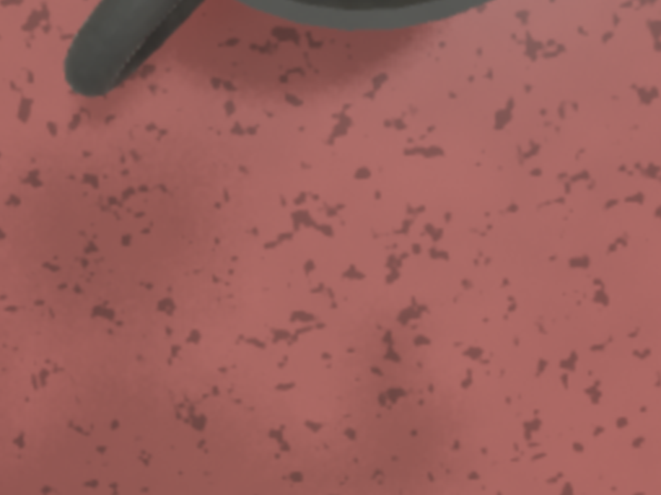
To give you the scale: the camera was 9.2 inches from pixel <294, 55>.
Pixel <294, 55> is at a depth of 9.2 inches.
